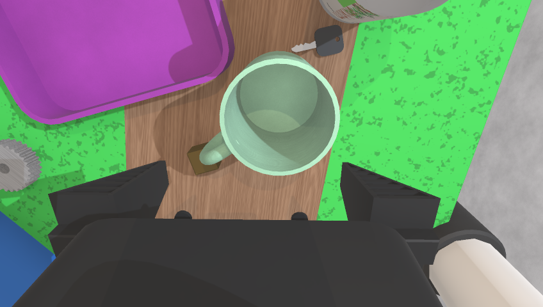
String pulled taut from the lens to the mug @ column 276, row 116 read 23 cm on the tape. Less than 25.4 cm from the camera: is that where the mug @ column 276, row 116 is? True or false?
True
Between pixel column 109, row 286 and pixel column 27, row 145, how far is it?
Straight line: 25.7 cm.
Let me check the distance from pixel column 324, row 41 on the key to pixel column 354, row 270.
It comes to 18.6 cm.
